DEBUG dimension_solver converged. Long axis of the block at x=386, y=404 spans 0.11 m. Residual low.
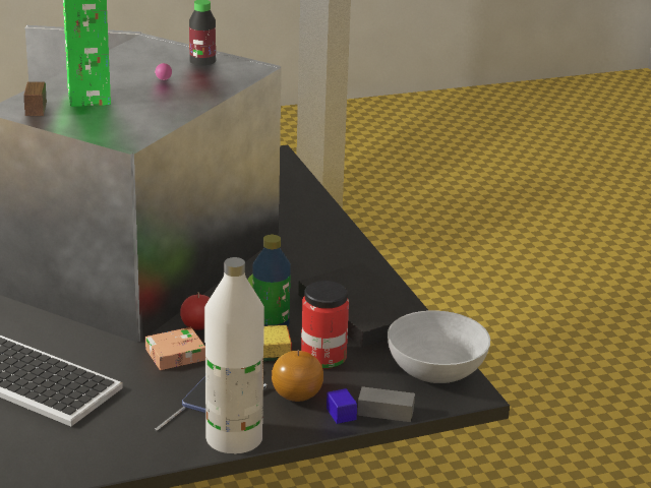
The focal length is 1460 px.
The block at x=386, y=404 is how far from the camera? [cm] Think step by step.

Physical span ≈ 11.0 cm (given)
Edge pixels: (358, 400), (413, 407)
Span in pixels = √((413 - 358)² + (407 - 400)²) = 55 px
Depth = focal length × physical span / span in pixels = 1460 × 11.0 / 55 = 292.0 cm
